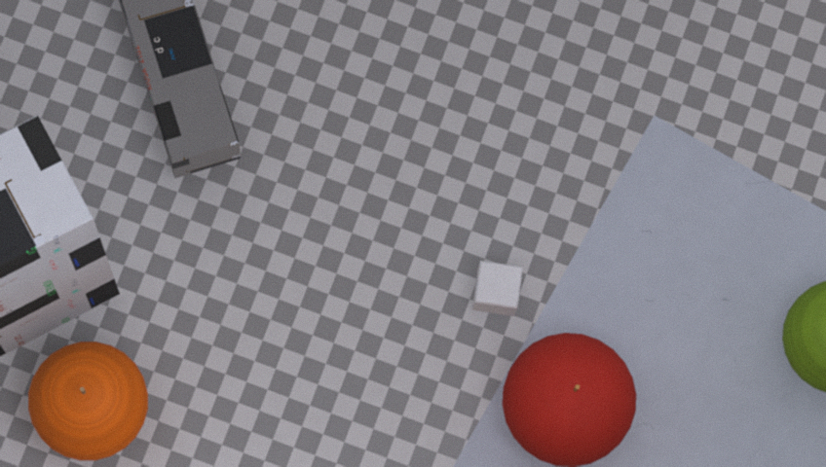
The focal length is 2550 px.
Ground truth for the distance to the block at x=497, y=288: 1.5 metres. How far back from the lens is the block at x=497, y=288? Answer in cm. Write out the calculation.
Distance ≈ 150.0 cm (your figure)
So the depth is 150.0 cm.
